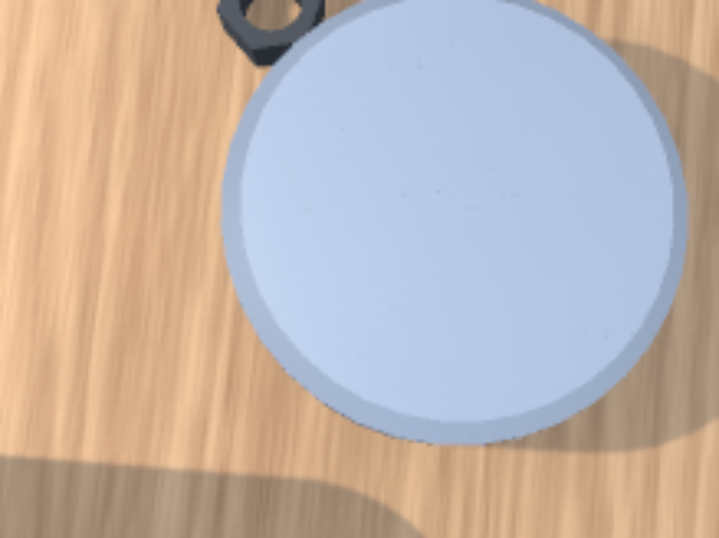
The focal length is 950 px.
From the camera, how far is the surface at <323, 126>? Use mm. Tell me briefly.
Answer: The surface at <323, 126> is at a depth of 170 millimetres.
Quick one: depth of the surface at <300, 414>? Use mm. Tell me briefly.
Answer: The distance between the lens and the surface at <300, 414> is 196 millimetres.
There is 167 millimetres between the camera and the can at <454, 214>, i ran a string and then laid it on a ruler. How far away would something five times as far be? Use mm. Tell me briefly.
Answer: It works out to 835 millimetres.
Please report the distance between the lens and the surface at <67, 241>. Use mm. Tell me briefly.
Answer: In camera coordinates, the surface at <67, 241> has a depth of 202 millimetres.
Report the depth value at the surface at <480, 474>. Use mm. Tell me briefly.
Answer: In camera coordinates, the surface at <480, 474> has a depth of 193 millimetres.
